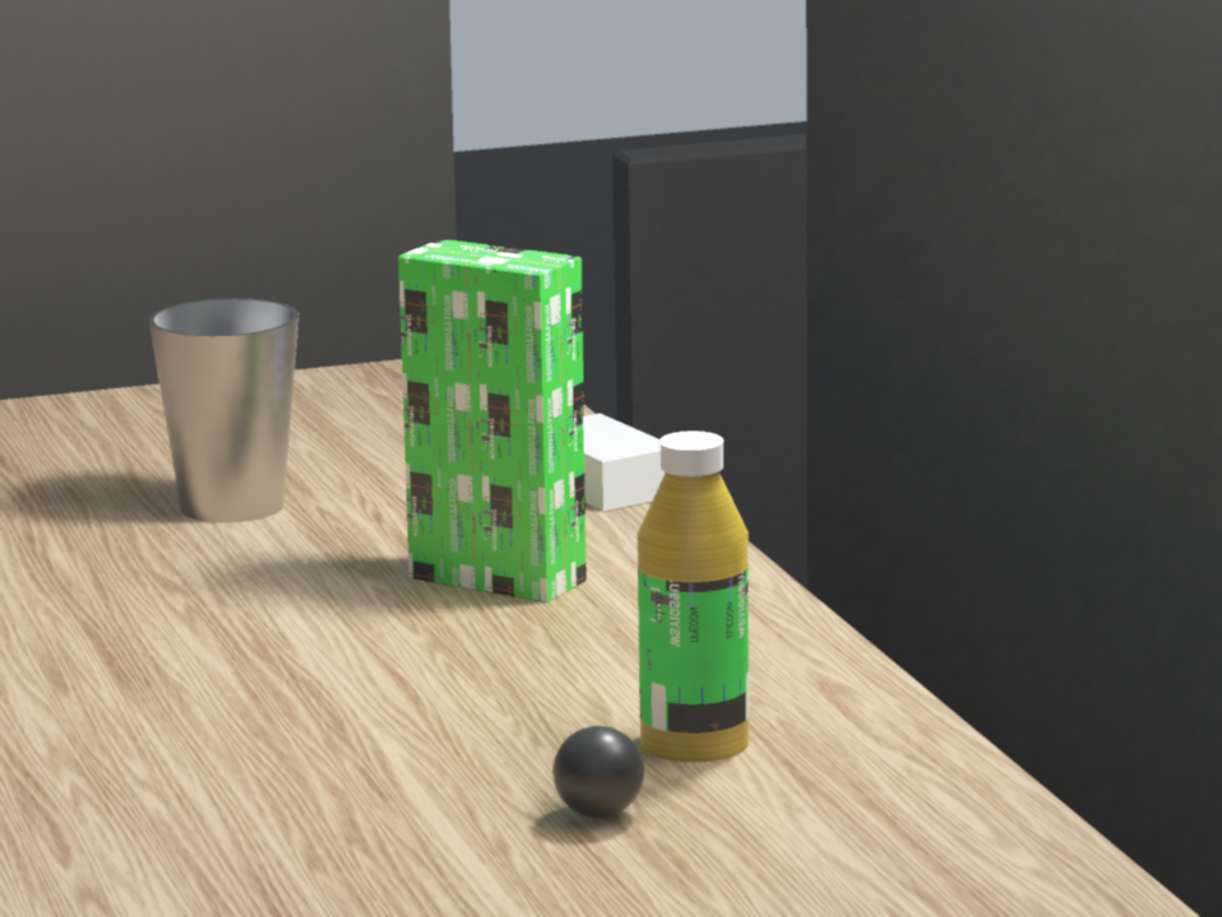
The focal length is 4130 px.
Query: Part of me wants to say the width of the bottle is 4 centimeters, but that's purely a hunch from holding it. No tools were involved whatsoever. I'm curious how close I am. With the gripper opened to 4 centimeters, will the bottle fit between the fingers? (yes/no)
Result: no
